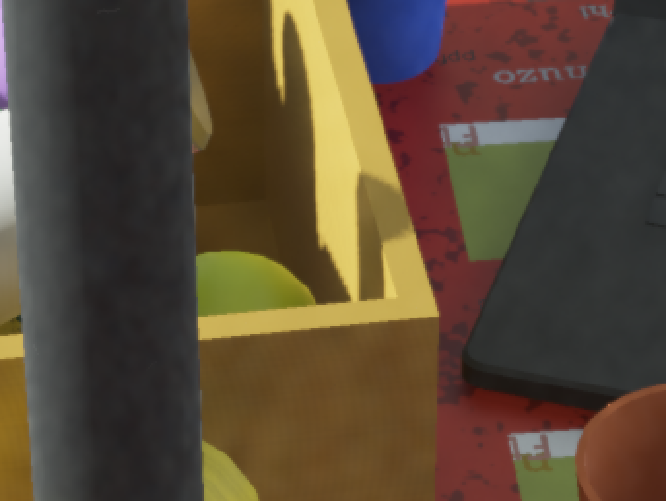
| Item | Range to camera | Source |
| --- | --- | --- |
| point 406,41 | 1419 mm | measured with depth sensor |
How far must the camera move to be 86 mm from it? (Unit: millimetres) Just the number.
1333

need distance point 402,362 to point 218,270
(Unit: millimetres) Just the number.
74

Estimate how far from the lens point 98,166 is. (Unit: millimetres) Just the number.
939

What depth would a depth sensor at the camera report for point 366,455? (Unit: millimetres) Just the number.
1099

